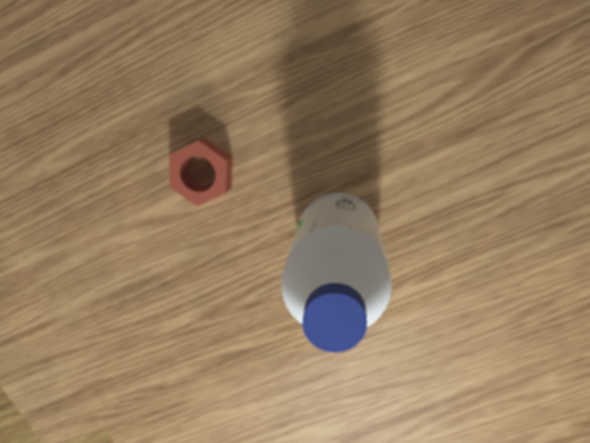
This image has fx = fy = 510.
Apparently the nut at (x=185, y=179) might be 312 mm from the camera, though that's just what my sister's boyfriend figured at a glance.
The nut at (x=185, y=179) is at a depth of 359 mm.
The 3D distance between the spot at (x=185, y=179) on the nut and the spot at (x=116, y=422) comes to 228 mm.
